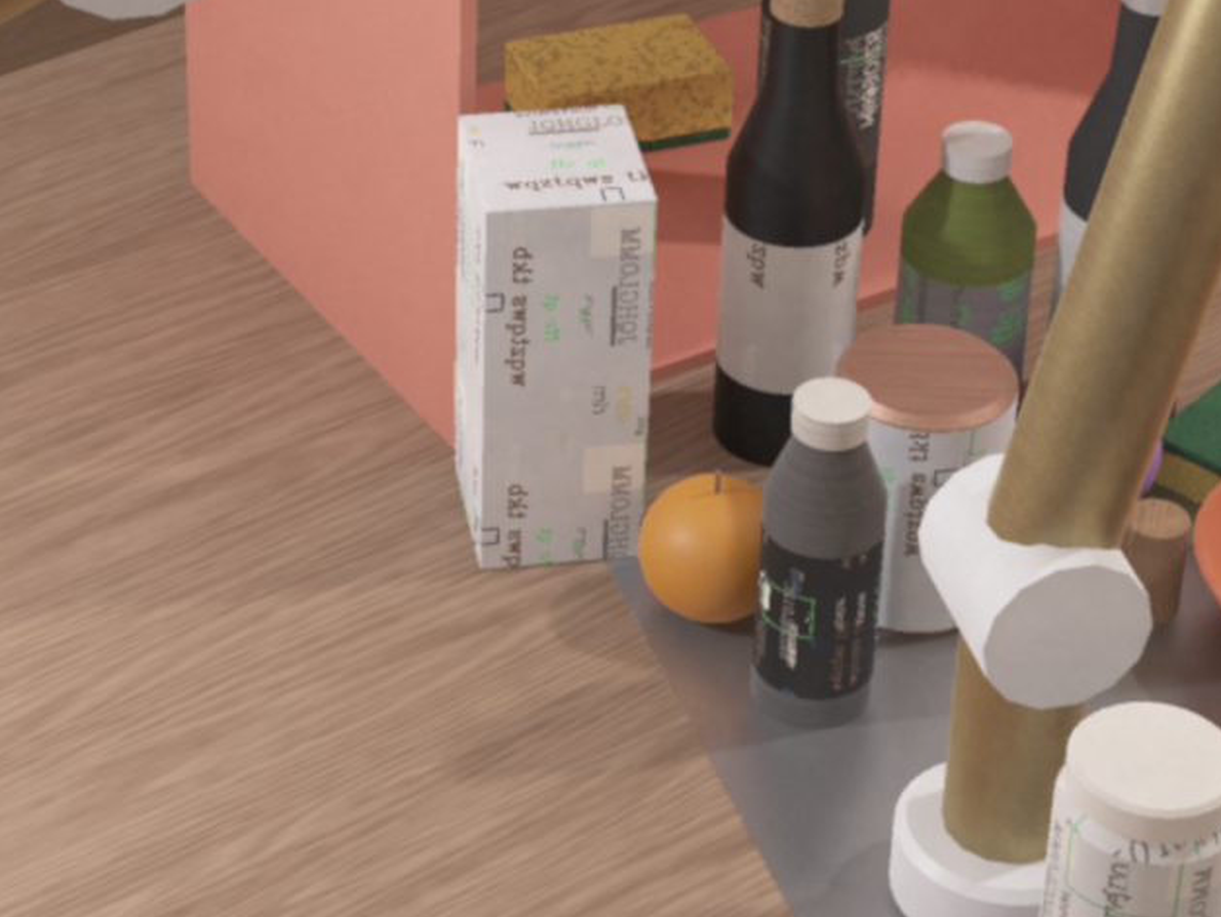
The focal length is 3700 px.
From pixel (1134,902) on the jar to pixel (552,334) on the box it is 0.37m.
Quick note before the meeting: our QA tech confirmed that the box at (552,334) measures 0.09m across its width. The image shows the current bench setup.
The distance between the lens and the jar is 1.32m.
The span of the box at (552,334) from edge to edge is 0.09m.
